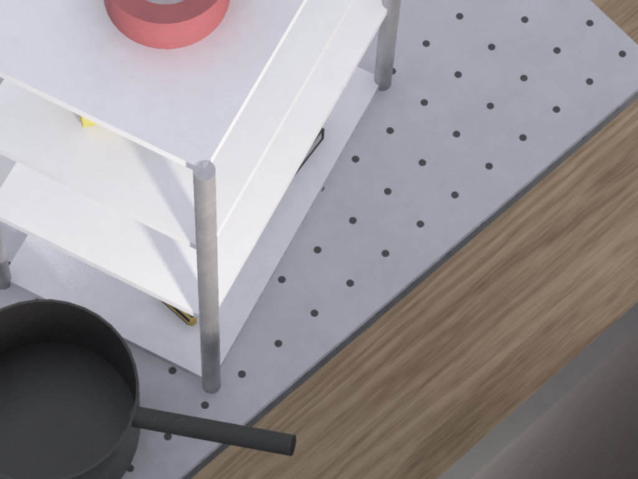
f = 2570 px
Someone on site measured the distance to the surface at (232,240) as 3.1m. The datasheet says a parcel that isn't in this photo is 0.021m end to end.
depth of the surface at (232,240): 3.1m.
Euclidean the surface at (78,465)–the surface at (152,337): 0.19m.
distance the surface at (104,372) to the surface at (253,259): 0.24m.
